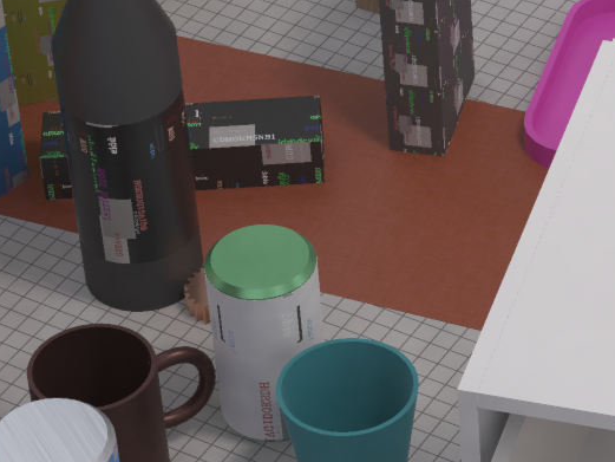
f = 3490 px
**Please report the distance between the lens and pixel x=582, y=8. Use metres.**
2.38 metres

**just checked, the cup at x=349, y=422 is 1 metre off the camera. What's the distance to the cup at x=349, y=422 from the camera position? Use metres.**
1 metre

